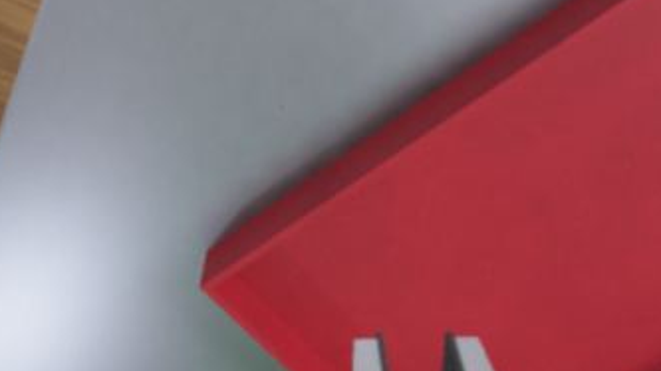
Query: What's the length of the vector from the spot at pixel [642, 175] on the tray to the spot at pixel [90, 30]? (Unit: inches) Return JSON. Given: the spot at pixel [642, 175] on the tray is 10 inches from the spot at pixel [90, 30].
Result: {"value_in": 10}
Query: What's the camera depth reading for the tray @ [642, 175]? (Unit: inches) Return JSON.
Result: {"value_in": 12.1}
